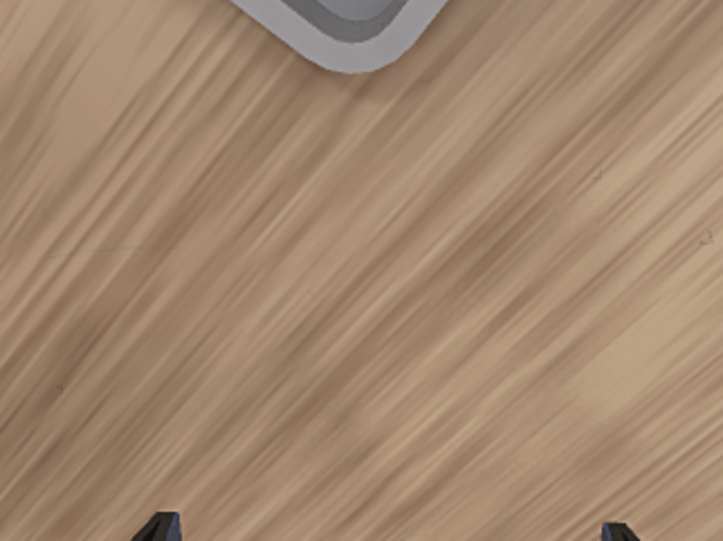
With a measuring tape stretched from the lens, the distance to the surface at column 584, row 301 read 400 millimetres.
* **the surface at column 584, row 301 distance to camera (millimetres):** 400
